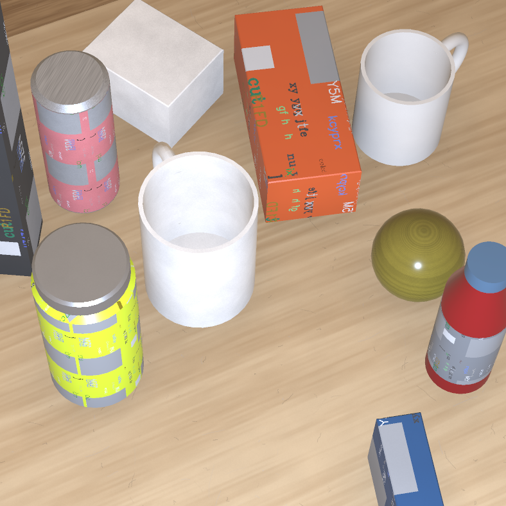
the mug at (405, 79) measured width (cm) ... 7
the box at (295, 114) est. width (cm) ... 7
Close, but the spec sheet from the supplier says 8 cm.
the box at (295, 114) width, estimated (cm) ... 8
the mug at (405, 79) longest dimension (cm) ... 11
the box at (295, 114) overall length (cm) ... 18
